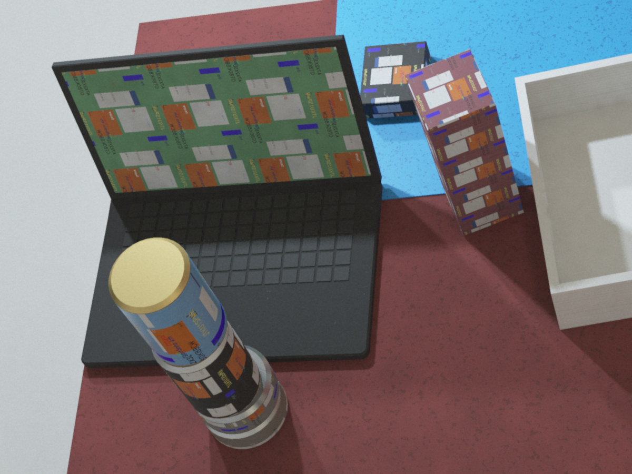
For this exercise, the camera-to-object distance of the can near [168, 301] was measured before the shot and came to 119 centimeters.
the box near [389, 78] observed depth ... 158 centimeters
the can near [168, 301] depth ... 119 centimeters
